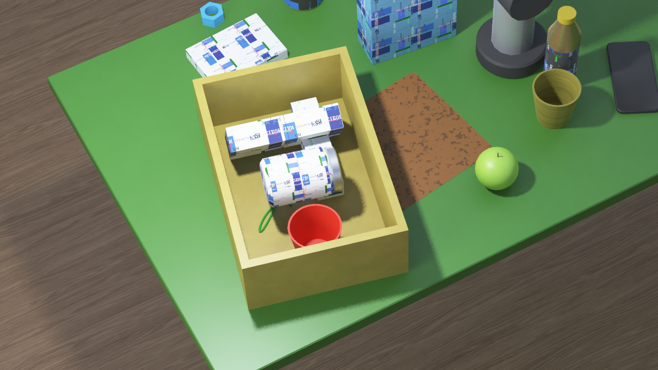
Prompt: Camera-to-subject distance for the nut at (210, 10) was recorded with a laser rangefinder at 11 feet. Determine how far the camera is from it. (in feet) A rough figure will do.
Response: According to the information above, 11 feet.

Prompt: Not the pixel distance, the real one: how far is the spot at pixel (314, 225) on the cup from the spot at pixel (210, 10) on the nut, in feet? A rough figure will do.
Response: 2 feet

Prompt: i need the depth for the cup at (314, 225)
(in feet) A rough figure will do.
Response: That's 10 feet.

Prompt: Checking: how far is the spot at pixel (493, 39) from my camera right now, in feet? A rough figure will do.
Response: That's 11 feet.

